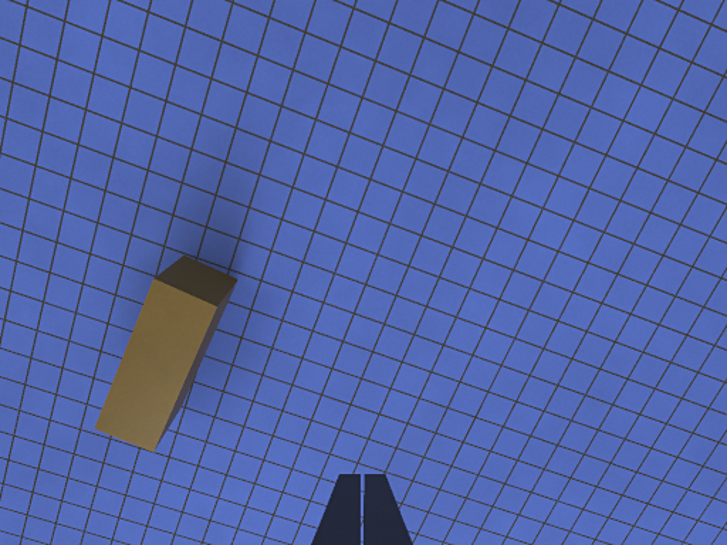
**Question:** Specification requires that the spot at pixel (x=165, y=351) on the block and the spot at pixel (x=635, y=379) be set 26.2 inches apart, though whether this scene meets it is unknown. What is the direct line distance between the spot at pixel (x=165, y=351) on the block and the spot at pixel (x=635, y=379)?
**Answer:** Looks like 6.1 inches.

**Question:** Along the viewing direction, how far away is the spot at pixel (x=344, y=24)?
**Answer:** Looks like 5.9 inches.

